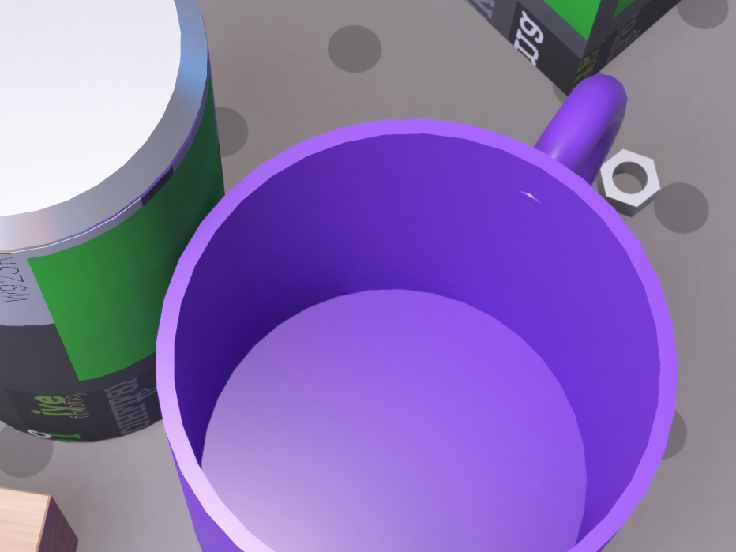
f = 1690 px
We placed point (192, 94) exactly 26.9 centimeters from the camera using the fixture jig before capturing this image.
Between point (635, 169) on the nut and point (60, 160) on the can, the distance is 17.3 centimeters.
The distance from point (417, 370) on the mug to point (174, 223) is 10.3 centimeters.
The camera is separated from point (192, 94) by 26.9 centimeters.
